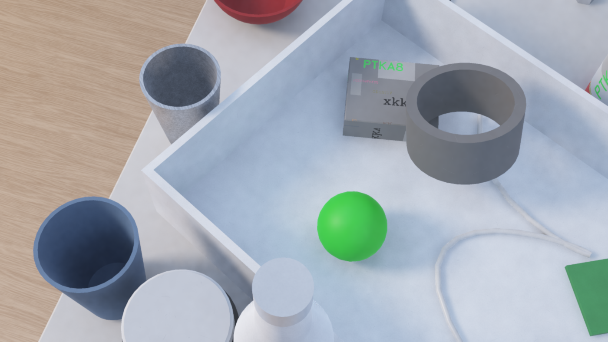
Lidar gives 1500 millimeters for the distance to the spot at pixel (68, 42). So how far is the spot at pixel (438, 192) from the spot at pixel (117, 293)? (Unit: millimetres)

286 millimeters.

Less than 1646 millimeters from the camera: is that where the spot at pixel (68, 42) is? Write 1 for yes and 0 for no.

1

